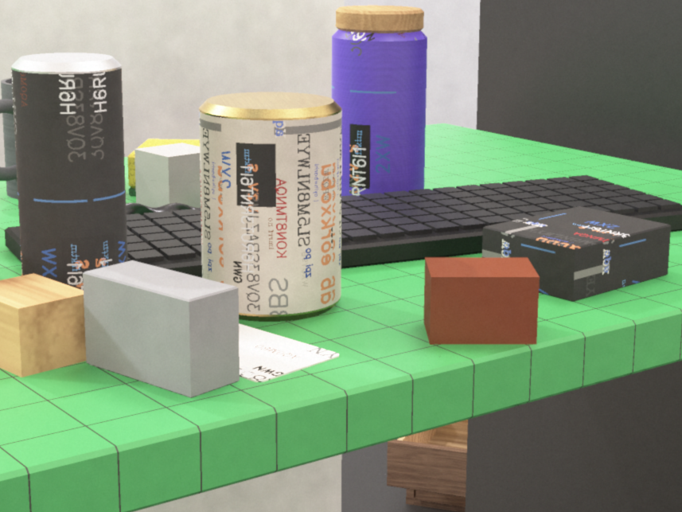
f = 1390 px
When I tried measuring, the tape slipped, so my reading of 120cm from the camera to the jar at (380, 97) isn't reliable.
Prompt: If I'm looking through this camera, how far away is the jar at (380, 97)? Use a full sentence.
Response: Measured from the camera, the jar at (380, 97) is 96.2cm away.

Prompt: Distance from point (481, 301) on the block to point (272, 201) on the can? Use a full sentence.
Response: Measured point to point, point (272, 201) on the can and point (481, 301) on the block are 11.6cm apart.

